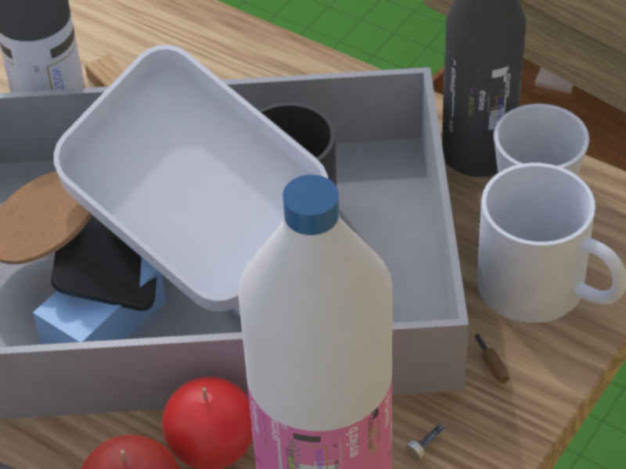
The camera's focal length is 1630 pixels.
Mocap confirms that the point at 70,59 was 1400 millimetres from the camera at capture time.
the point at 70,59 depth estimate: 1400 millimetres
